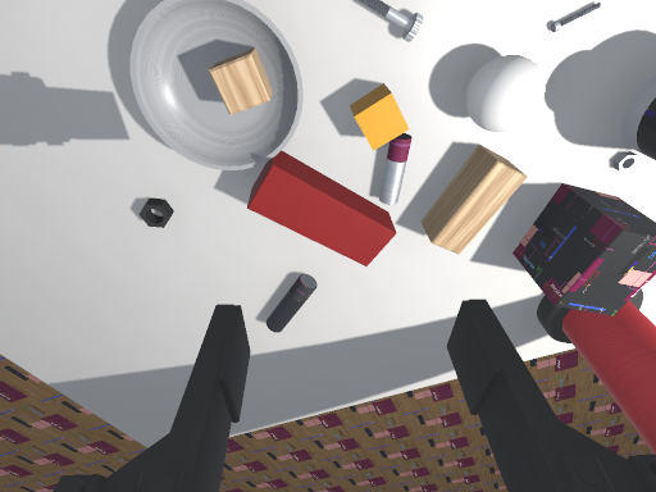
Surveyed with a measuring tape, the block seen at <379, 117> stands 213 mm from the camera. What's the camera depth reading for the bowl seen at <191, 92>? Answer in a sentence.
That's 219 mm.

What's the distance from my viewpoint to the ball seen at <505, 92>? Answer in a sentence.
That's 195 mm.

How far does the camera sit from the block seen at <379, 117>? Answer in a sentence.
That's given as 213 mm.

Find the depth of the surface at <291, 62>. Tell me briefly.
Depth: 198 mm.

